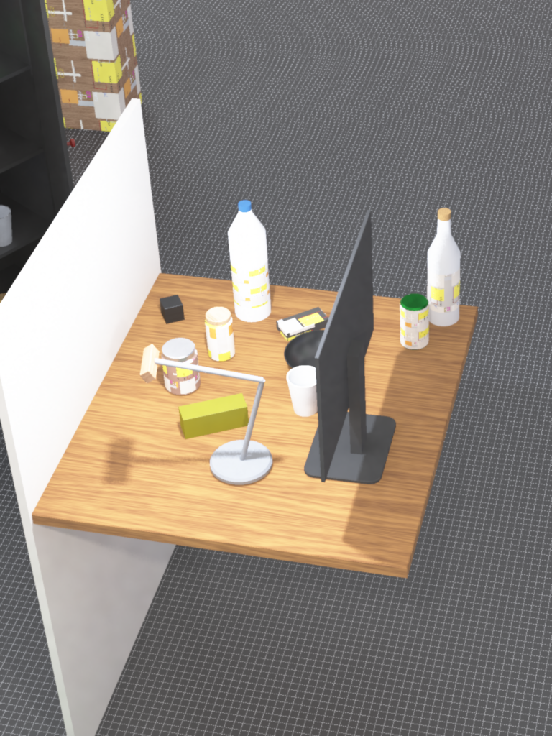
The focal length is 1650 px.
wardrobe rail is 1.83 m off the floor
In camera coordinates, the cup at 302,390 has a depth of 3.65 m.
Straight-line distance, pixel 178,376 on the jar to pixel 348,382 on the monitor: 0.47 m.
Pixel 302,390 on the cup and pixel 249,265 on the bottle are 0.4 m apart.
